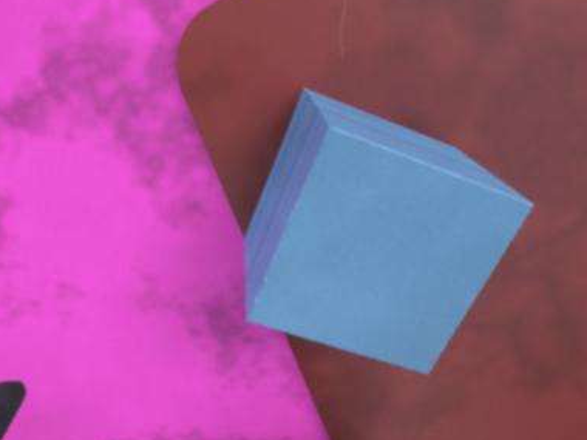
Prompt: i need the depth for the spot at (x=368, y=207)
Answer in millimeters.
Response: 101 mm

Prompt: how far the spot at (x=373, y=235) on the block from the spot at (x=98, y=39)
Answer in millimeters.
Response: 80 mm

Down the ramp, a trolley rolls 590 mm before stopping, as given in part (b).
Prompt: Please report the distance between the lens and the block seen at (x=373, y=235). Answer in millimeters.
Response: 103 mm

